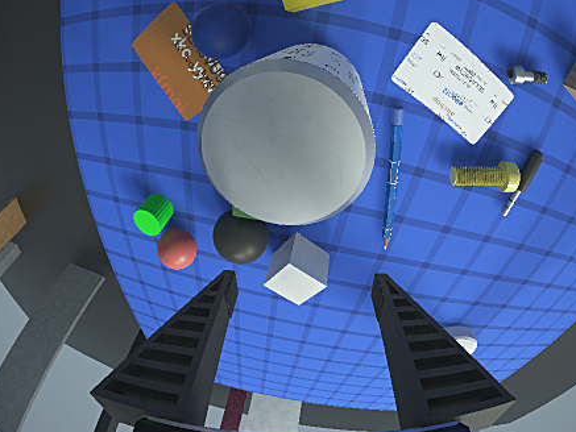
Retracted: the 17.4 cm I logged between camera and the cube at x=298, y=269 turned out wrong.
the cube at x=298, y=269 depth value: 24.8 cm.
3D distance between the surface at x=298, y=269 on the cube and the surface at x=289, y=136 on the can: 16 cm.
